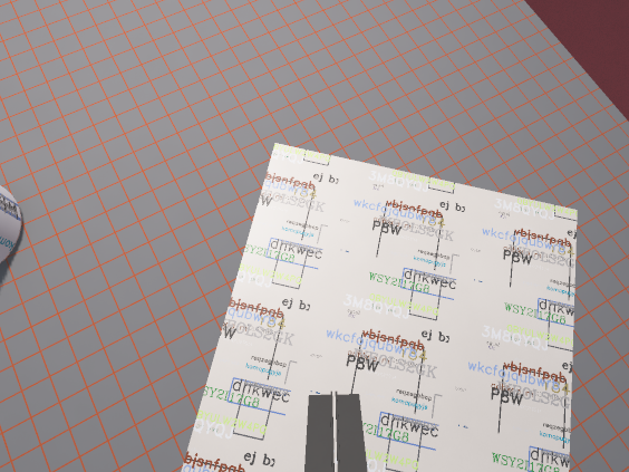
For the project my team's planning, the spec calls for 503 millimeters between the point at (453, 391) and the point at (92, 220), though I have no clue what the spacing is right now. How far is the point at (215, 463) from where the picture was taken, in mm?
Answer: It's 252 millimeters away.
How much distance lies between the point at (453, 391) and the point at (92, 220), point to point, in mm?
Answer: It comes to 244 millimeters.
